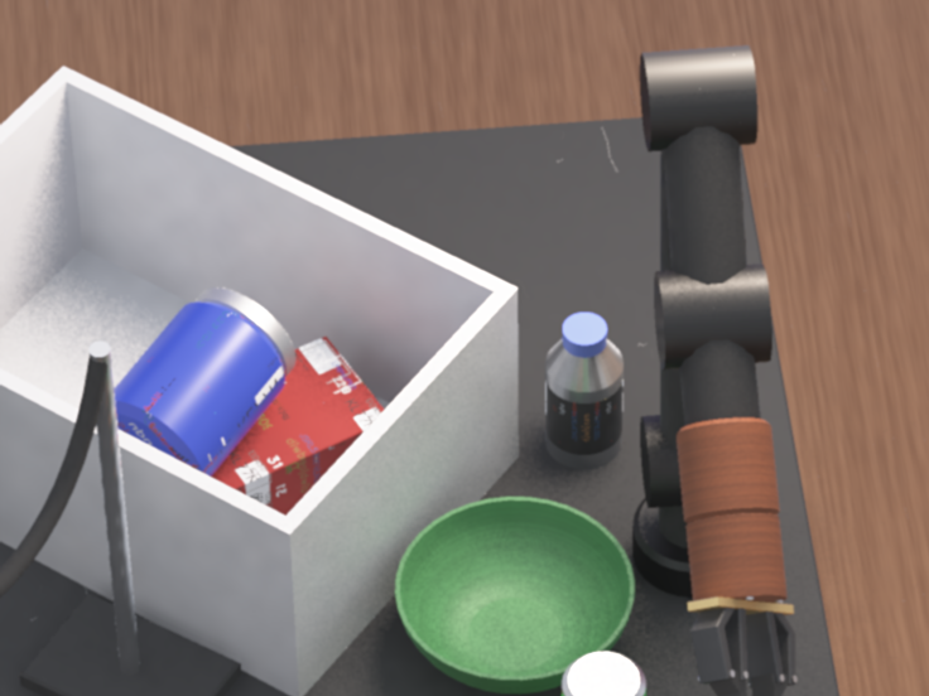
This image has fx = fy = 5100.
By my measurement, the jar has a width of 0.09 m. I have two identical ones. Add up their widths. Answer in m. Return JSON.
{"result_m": 0.18}

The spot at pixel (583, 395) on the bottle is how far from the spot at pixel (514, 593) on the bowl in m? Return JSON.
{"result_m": 0.15}

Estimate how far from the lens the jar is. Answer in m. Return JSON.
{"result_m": 3.51}

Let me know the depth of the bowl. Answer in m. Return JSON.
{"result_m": 3.59}

